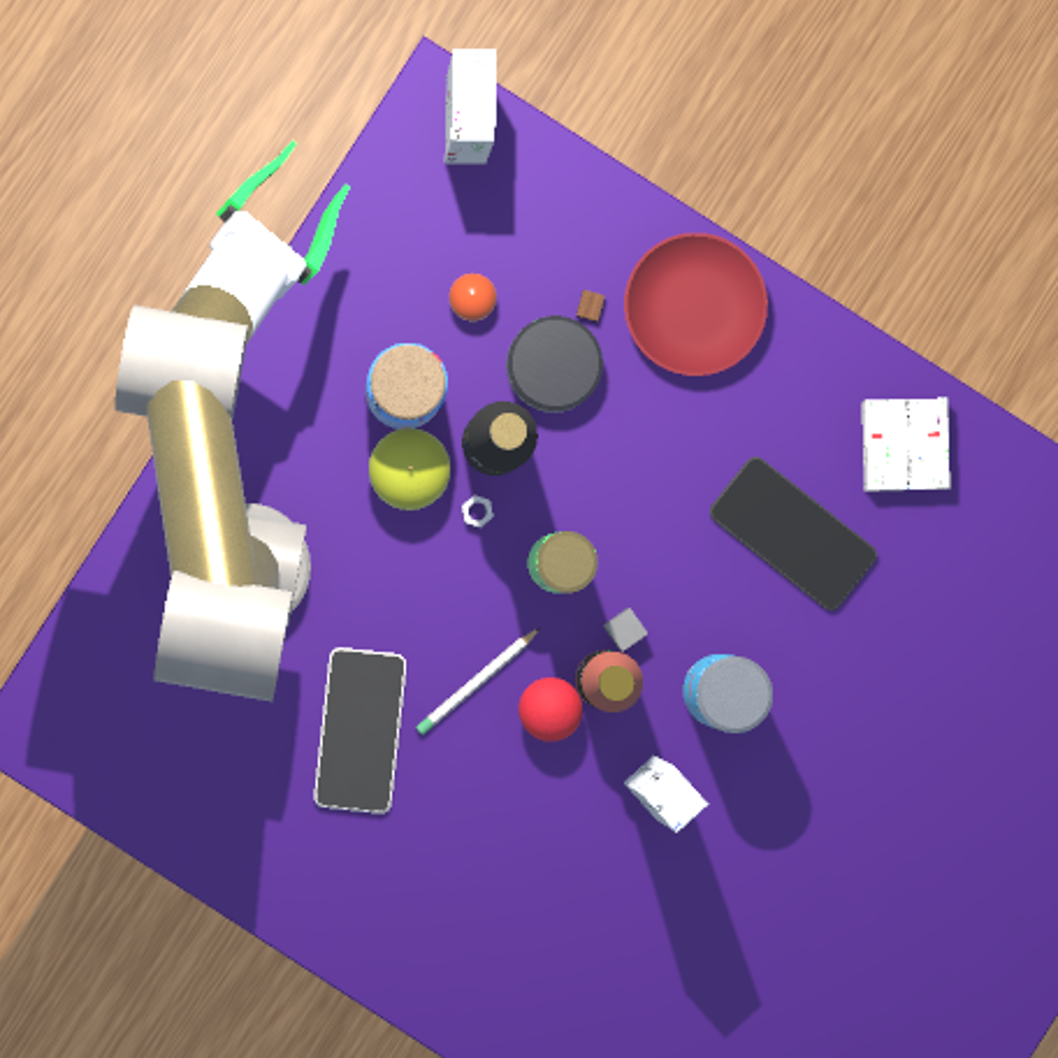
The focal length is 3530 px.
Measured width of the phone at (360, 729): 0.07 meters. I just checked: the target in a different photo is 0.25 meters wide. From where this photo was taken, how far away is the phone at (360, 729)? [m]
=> 3.33
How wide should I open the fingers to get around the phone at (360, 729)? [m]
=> 0.07
